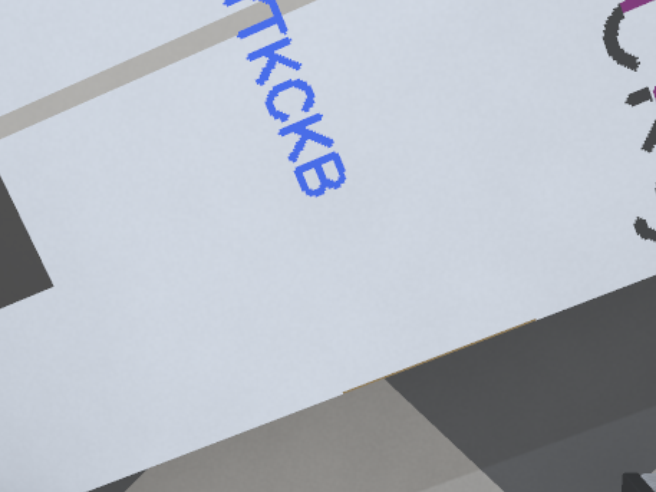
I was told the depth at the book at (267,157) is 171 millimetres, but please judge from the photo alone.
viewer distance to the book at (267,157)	108 millimetres
